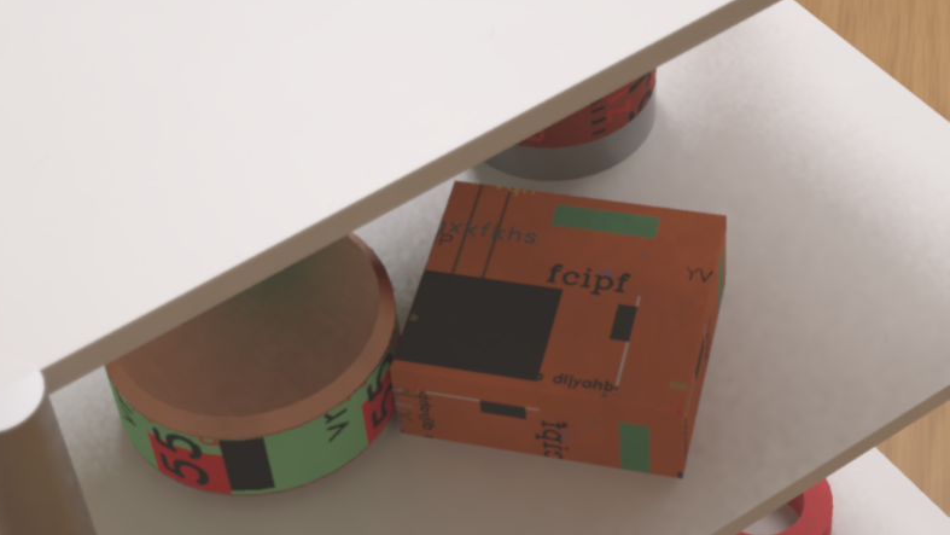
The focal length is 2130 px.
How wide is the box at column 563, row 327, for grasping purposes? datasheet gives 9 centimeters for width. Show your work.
Physical size = 9.0 cm (from the question)
So the width is 9.0 cm.
